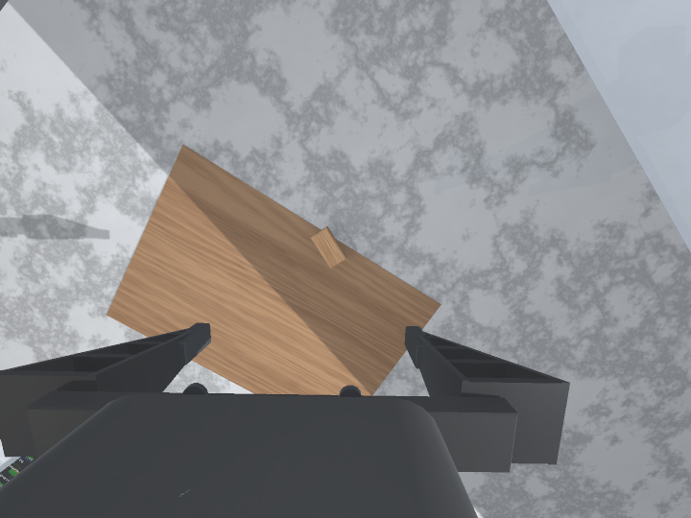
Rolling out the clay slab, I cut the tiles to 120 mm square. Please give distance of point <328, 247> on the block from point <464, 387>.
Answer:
232 mm
